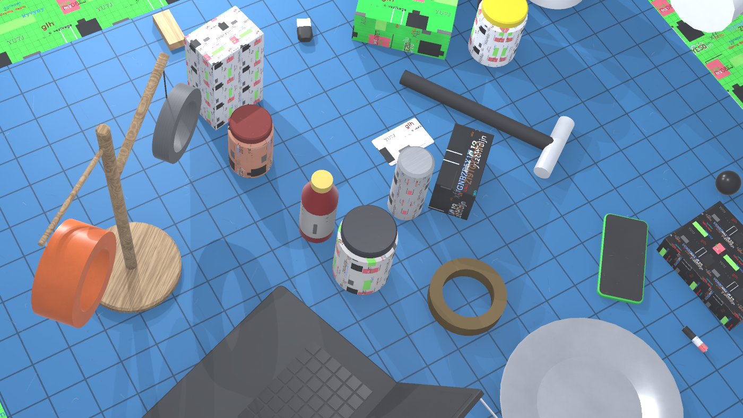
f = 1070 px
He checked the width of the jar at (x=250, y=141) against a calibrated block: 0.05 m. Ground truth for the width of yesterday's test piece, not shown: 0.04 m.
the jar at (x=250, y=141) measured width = 0.05 m
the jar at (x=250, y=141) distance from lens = 1.2 m
